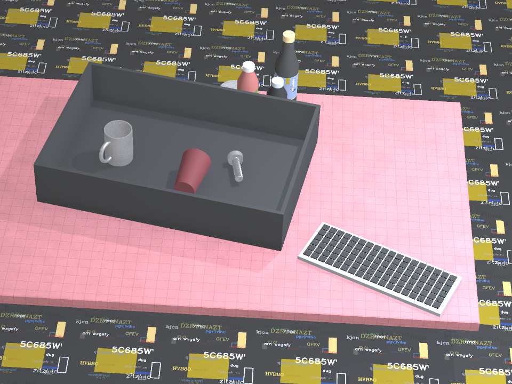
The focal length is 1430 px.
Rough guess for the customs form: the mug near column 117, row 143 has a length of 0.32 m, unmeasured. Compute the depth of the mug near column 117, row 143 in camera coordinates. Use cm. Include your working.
Actual size ≈ 11.2 cm
Opposite edges: (116, 120), (116, 166)
Size in the image = 166 - 120 = 46 px
Depth = focal length * actual size / size in the image = 1430 * 11.2 / 46 = 348.2 cm
